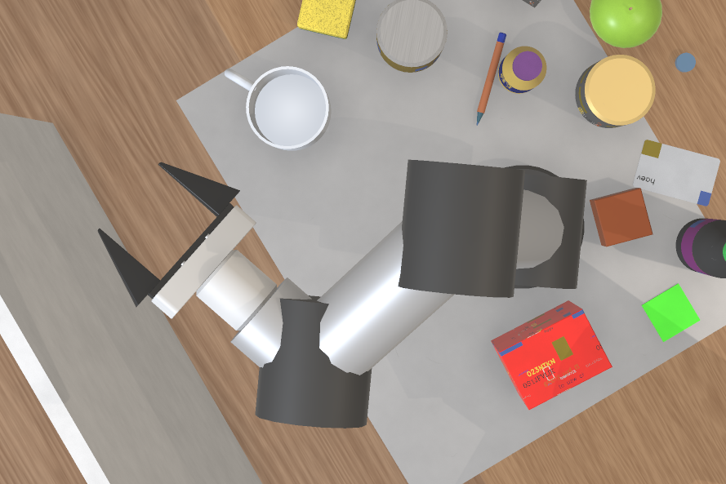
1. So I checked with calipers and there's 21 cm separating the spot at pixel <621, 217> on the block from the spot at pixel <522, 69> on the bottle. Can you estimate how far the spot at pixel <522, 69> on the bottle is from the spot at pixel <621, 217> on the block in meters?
0.21 m
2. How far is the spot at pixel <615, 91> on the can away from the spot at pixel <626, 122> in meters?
0.04 m
